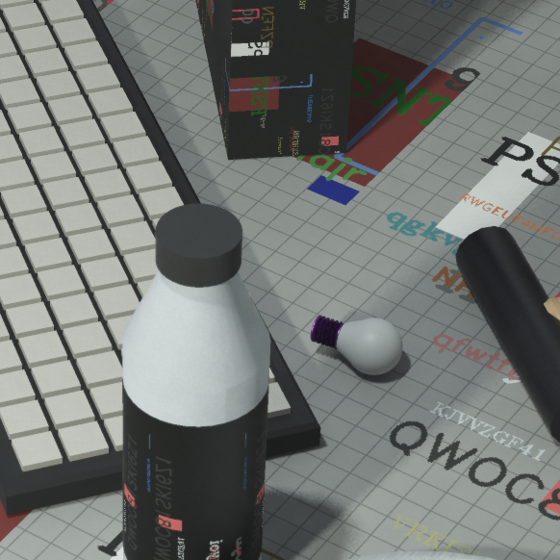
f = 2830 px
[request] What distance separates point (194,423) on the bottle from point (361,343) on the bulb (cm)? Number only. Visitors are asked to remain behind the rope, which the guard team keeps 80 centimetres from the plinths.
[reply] 17.4
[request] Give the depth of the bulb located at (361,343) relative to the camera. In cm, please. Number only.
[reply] 115.9
